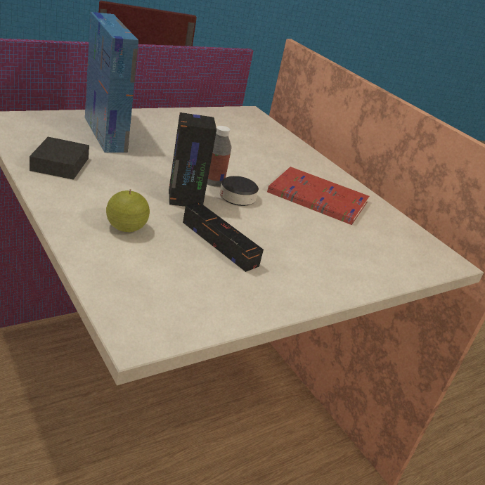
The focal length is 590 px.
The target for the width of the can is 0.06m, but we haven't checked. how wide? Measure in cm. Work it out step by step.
Depth ≈ 131.2 cm
Edge pixels: (220, 187), (256, 194)
Apparent span = √((256 - 220)² + (194 - 187)²) = 37 px
Physical span = depth × apparent span / focal length = 131.2 × 37 / 590 = 8.2 cm
